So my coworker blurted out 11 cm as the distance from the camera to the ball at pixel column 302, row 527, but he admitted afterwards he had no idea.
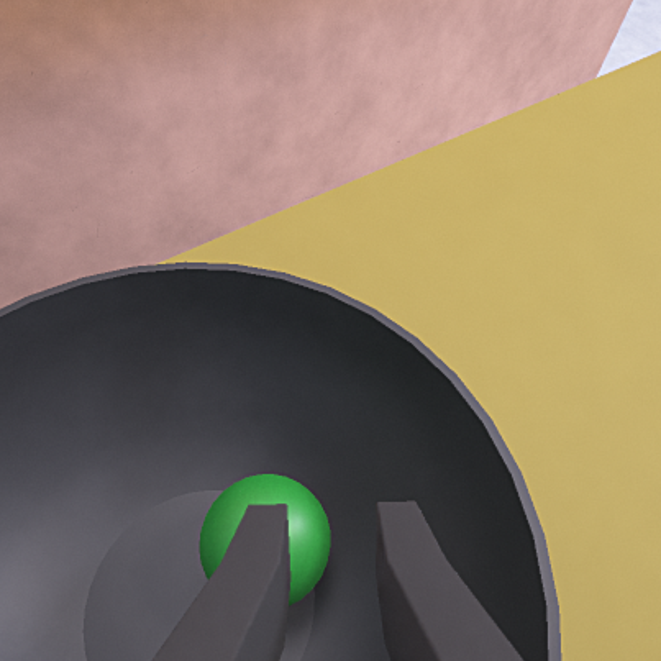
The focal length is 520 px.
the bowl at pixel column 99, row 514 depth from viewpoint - 19 cm.
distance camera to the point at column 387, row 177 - 32.1 cm.
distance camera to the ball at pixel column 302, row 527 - 15.3 cm.
